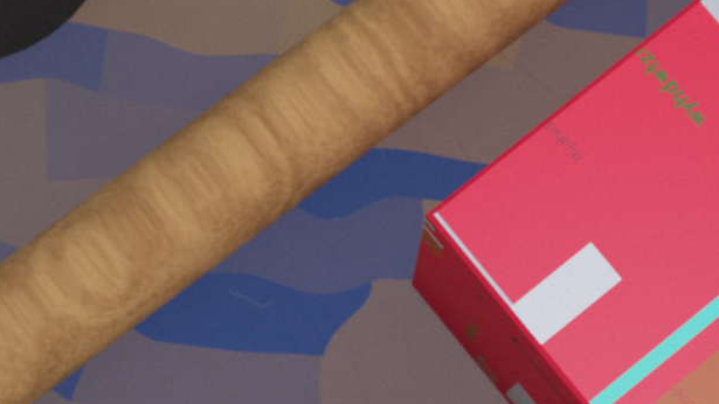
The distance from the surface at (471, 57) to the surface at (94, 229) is 0.077 m.
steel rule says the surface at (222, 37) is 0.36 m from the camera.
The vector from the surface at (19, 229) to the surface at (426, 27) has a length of 0.089 m.
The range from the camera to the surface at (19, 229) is 0.353 m.
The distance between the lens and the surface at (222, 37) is 0.36 m.
